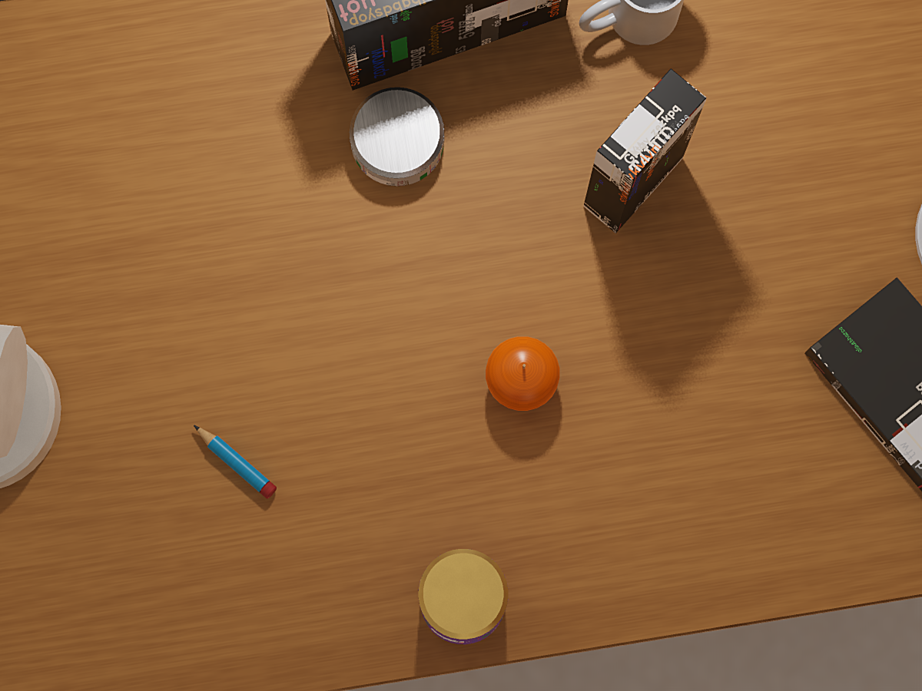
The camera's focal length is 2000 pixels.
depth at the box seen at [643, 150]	164 cm
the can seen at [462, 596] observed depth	164 cm
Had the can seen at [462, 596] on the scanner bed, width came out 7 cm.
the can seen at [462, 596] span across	7 cm
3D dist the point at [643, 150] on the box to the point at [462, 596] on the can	37 cm
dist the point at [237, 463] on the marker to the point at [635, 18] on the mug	50 cm
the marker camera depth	167 cm
